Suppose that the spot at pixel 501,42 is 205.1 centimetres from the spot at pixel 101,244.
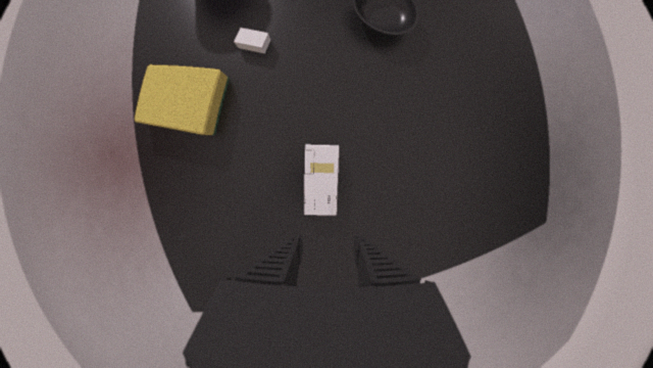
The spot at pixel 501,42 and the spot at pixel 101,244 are 205.1 centimetres apart.
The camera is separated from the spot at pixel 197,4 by 22.1 centimetres.
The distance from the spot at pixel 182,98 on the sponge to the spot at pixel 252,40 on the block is 10.8 centimetres.
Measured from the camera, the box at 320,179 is 25.3 centimetres away.
